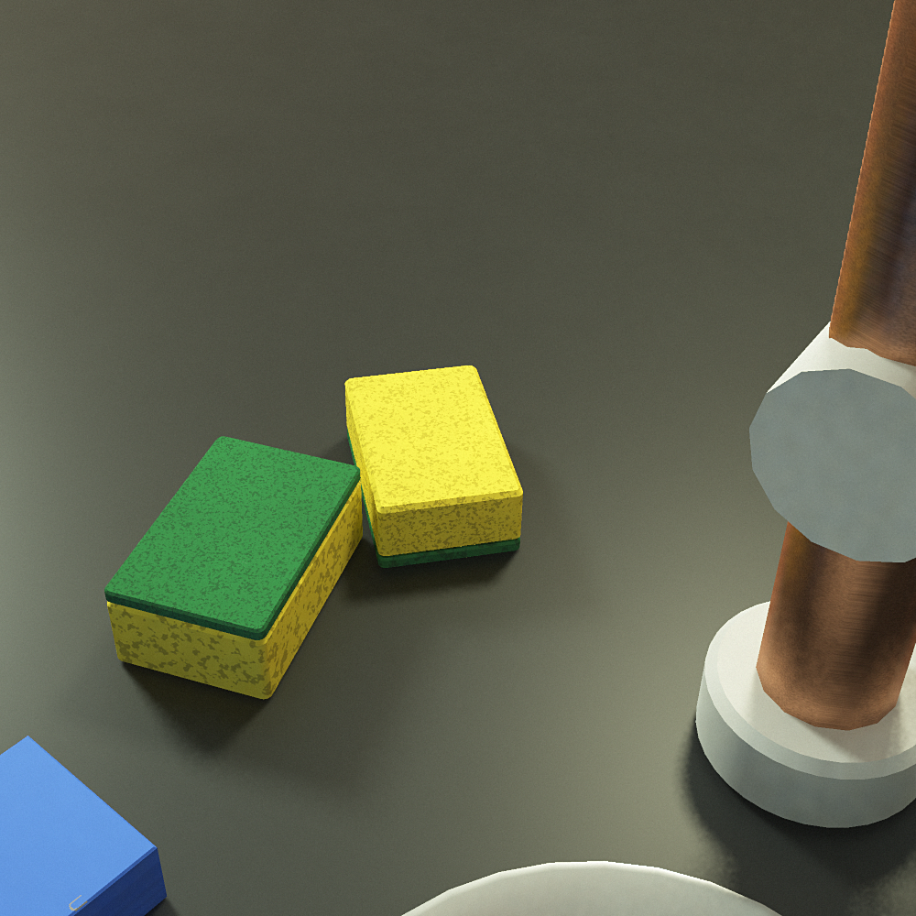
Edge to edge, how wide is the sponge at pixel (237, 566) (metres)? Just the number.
0.075

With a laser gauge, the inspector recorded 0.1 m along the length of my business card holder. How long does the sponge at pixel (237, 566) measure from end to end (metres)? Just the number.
0.108

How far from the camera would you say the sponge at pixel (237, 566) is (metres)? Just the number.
0.542

